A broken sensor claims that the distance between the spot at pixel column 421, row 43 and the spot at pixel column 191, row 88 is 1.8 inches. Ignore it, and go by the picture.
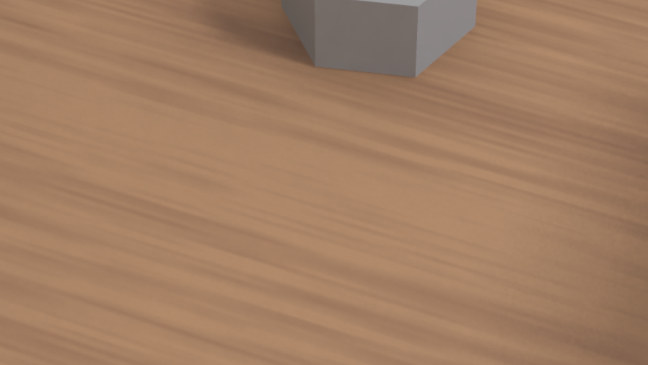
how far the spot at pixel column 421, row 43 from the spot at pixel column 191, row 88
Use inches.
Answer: 2
